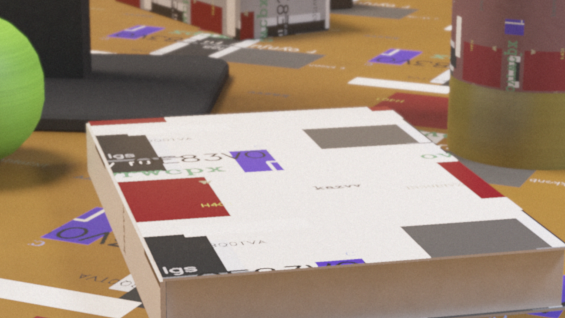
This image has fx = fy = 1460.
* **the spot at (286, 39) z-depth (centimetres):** 106.5
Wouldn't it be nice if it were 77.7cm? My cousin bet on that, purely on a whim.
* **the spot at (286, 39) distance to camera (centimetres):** 106.5
